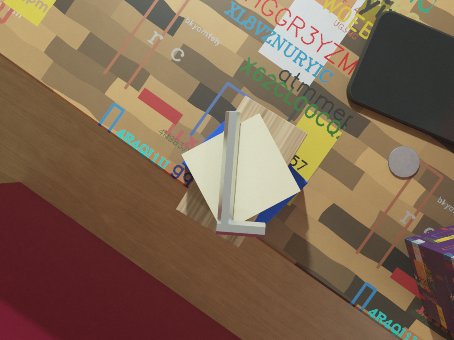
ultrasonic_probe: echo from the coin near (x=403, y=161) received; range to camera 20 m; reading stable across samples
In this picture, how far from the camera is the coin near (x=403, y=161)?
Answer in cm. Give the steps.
20 m can't be right, so I'll go by the picture.
Physical size: about 2.5 cm
Endpoints: (387, 161), (419, 161)
Size in pixels = 419 - 387 = 32 px
Focal length: about 550 px
Distance = focal length * physical size / size in pixels = 550 * 2.5 / 32 = 43.0 cm
